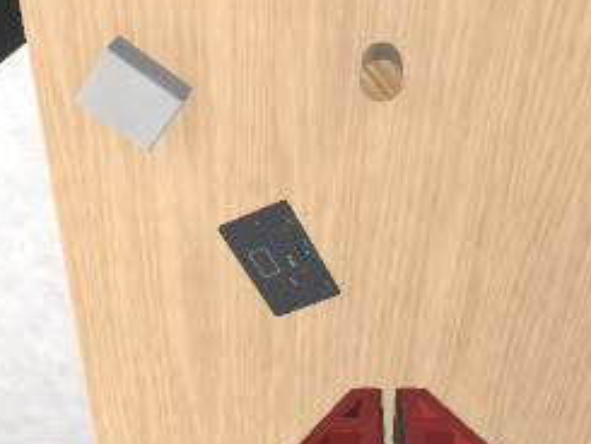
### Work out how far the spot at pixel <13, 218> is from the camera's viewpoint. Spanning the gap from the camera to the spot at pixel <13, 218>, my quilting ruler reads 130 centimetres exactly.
According to the information above, 130 centimetres.

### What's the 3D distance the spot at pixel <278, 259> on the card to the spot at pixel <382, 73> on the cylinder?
15.9 centimetres

